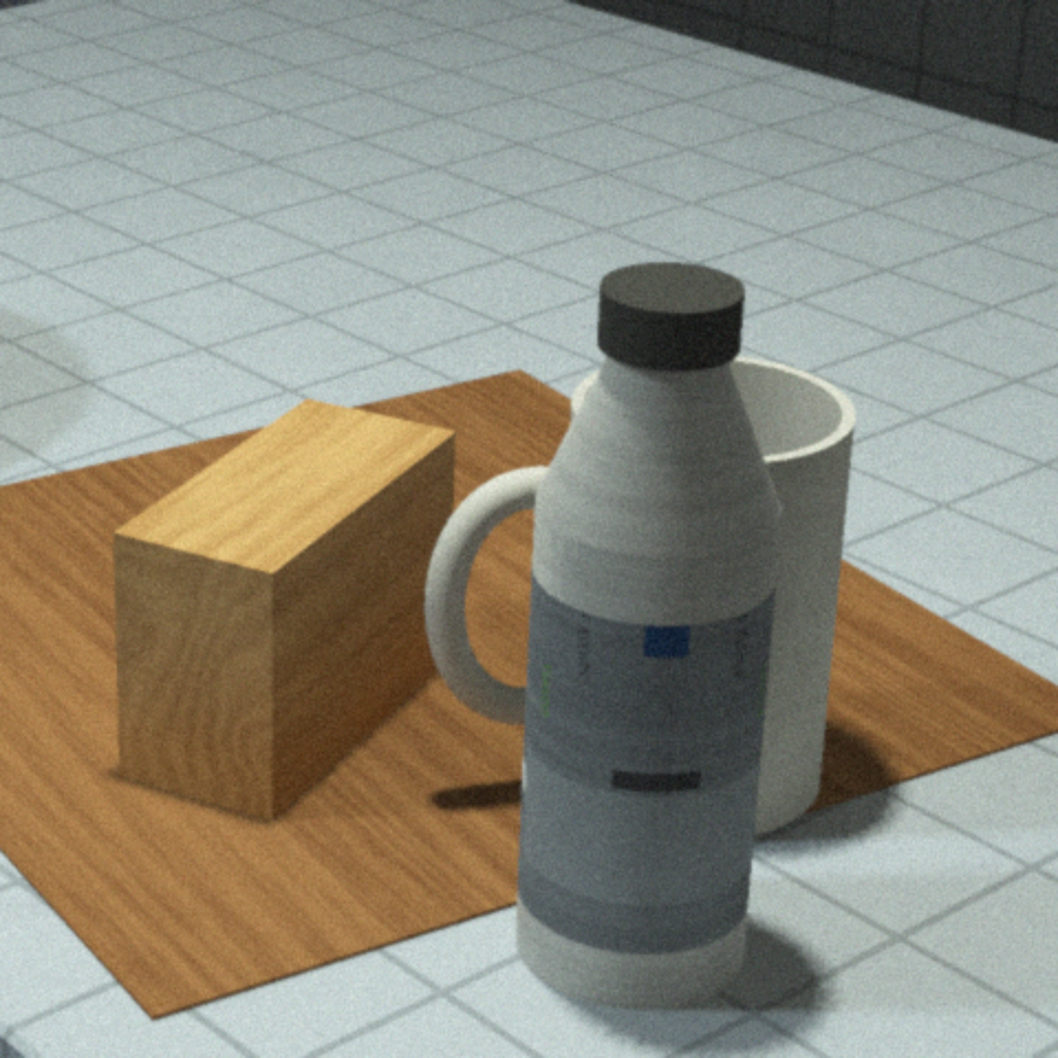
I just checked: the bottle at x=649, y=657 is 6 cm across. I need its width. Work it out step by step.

Actual span = 6.0 cm (as stated)
There's nothing to calculate: the width is 6.0 cm.
